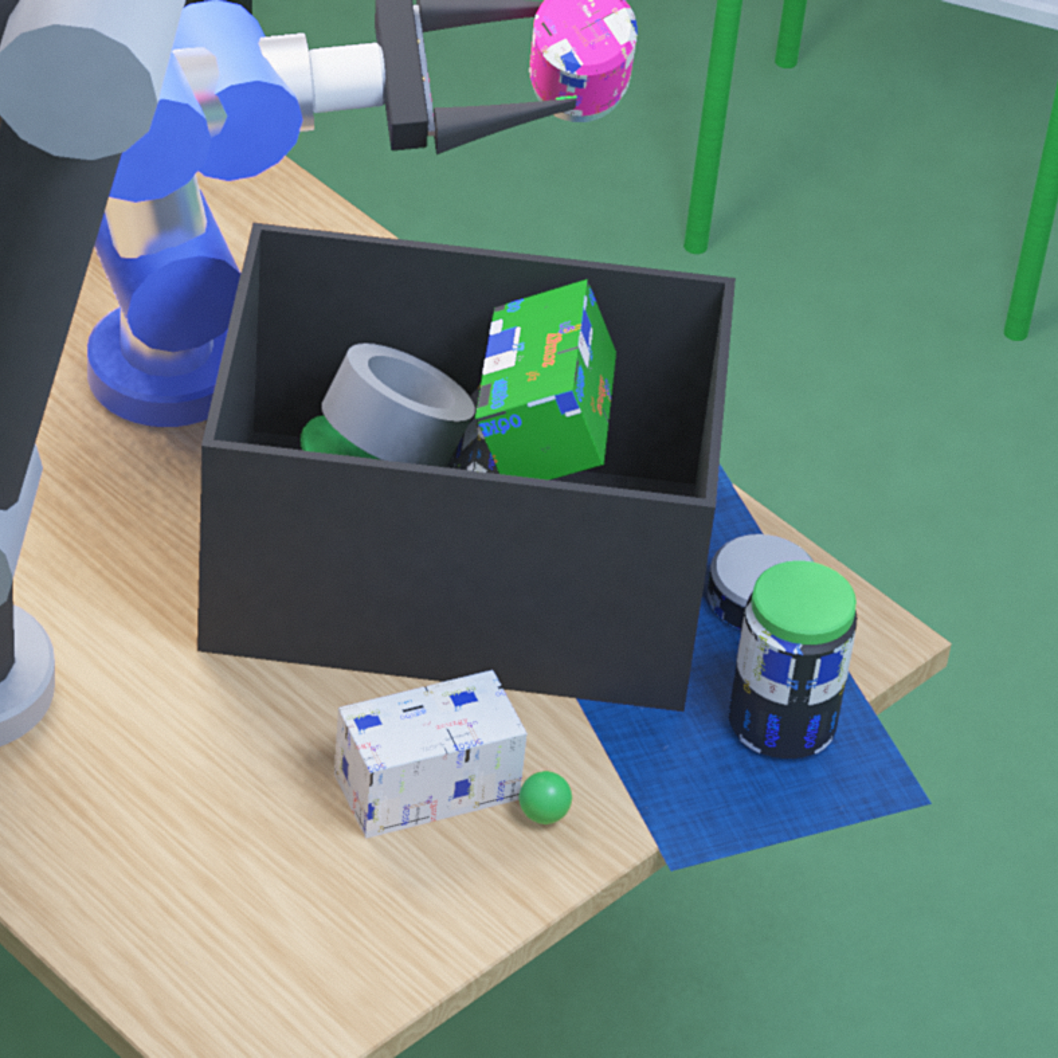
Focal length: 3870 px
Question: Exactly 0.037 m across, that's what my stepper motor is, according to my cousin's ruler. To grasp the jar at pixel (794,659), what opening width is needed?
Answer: about 0.08 m

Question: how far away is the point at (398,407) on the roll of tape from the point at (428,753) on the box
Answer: about 0.29 m

